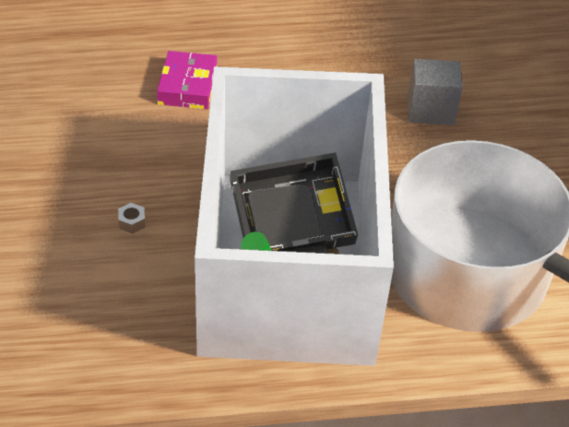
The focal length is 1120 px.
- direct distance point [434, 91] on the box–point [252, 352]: 46 cm
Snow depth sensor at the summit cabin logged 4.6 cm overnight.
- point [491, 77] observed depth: 161 cm
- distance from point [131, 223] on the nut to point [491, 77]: 57 cm
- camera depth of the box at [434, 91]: 150 cm
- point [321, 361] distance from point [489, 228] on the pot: 30 cm
